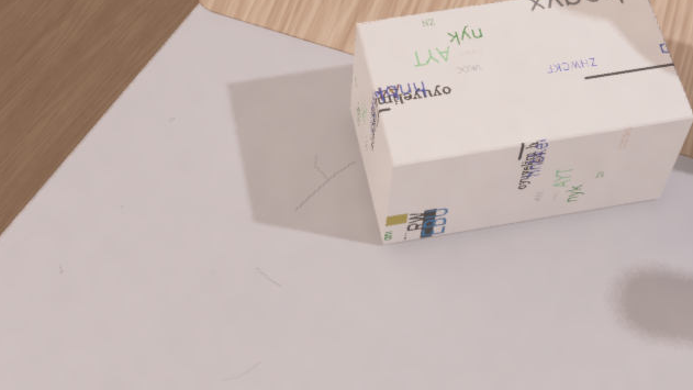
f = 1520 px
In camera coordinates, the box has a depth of 65cm.
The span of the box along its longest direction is 15cm.
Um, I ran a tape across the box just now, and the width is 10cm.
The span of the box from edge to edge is 10cm.
